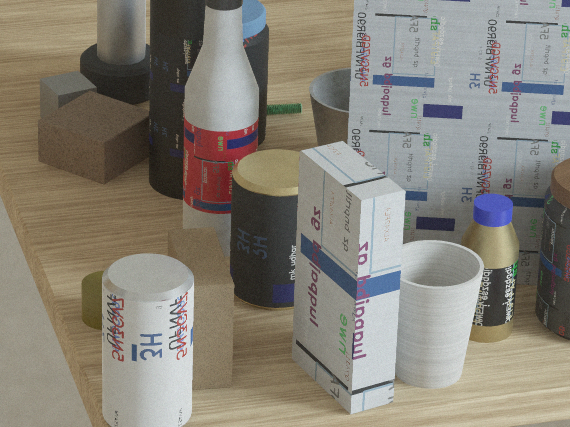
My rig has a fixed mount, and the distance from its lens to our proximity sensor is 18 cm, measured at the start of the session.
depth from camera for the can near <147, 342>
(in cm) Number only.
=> 195
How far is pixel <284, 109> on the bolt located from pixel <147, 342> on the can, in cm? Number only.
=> 55
